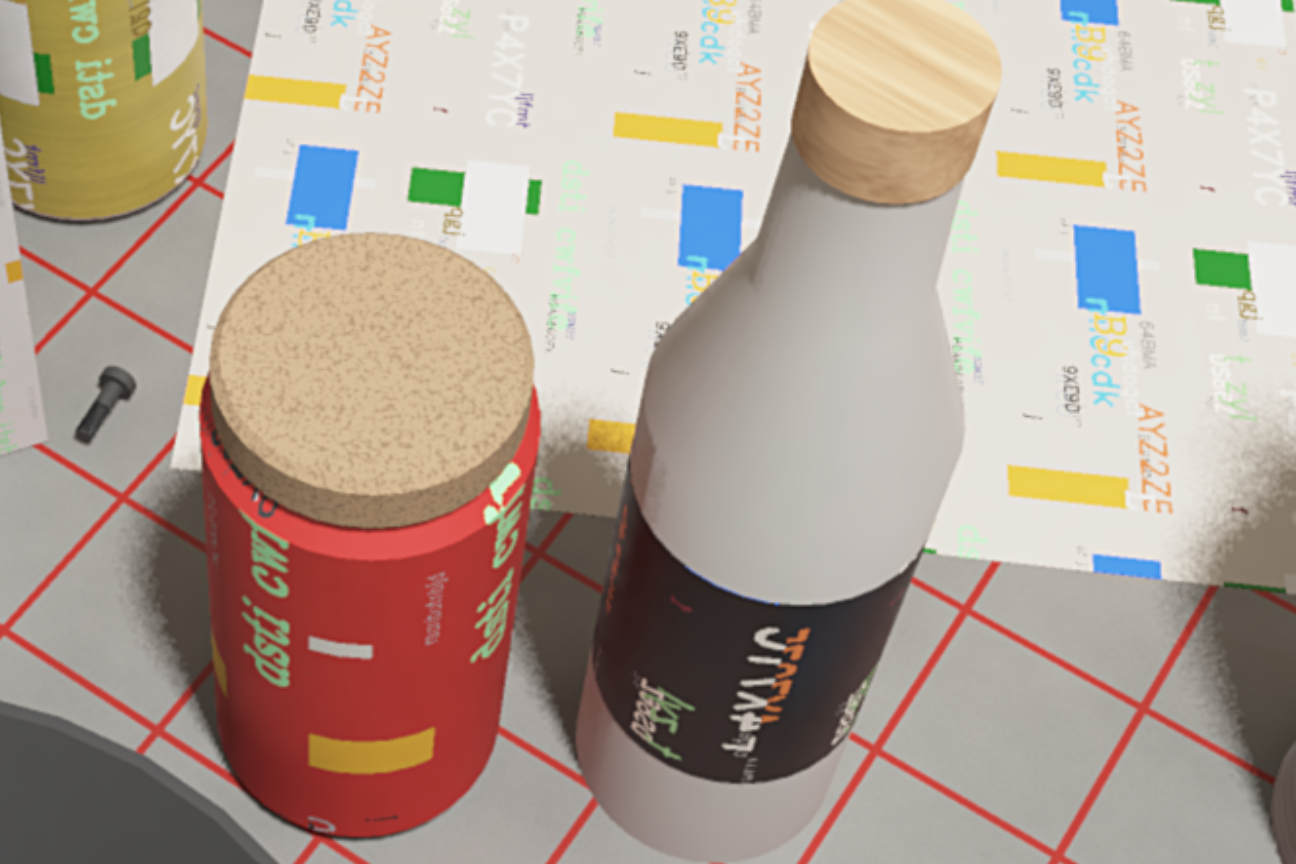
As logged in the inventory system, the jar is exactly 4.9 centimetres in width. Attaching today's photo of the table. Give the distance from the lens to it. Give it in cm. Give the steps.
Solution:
True size = 4.9 cm (from the question)
Endpoints: (205, 534), (526, 534)
Size in the image = 526 - 205 = 321 px
Focal length ≈ 2440 px
Distance from the camera = focal length · true size / size in the image = 2440 · 4.9 / 321 = 37.2 cm
